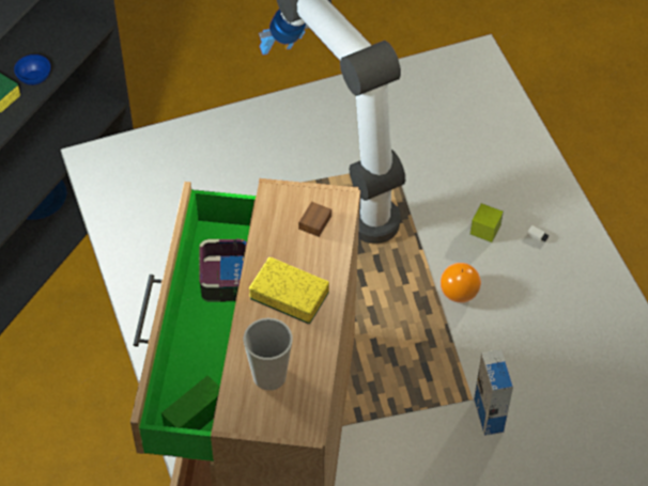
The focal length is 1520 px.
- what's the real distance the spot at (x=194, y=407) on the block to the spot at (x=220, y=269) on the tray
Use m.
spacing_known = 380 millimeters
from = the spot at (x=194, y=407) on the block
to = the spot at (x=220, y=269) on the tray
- 0.38 metres.
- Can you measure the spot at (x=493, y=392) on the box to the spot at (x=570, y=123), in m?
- Around 2.03 metres.
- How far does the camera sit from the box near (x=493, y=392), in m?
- Around 3.33 metres.
